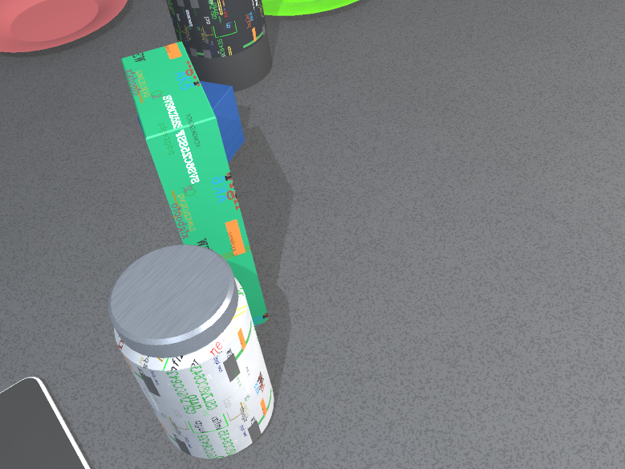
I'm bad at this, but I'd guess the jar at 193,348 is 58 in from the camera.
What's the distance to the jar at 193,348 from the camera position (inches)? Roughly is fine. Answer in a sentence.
Along the camera's viewing axis, the jar at 193,348 is 13 in out.
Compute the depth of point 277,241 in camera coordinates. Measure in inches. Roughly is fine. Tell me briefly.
The depth at point 277,241 is 21 in.
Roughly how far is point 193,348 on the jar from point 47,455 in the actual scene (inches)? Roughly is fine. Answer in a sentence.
In the real scene, point 193,348 on the jar and point 47,455 are separated by 6 in, point to point.
